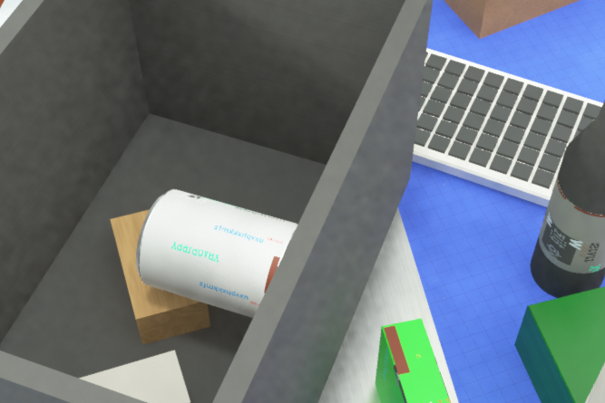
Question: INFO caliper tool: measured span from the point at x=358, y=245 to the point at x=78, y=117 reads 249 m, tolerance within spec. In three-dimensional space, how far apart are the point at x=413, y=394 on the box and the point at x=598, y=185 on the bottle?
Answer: 196 mm

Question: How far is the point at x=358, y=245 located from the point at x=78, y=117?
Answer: It looks closer to 249 mm, so I'd double-check that 249 m.

